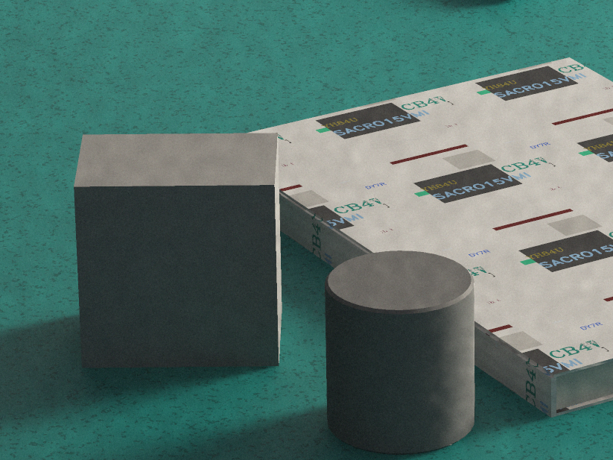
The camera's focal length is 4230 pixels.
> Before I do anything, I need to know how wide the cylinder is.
~0.05 meters
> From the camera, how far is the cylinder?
~1.31 meters
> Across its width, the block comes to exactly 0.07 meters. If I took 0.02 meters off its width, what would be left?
0.05 meters
